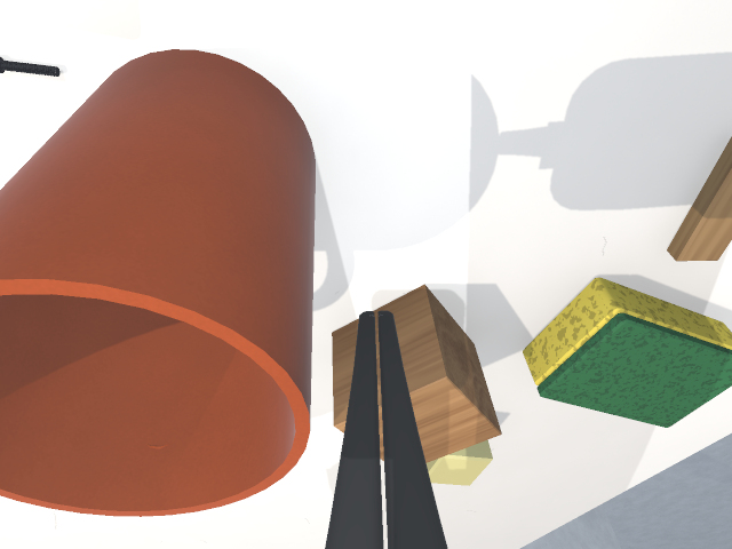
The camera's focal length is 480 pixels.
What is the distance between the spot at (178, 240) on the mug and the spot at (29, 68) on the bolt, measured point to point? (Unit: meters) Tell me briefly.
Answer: Around 0.11 m.
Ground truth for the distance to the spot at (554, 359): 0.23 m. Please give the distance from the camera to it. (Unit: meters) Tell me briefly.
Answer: Using the given value, 0.23 m.
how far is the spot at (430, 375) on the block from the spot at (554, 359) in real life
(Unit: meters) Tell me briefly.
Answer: Straight line: 0.08 m.
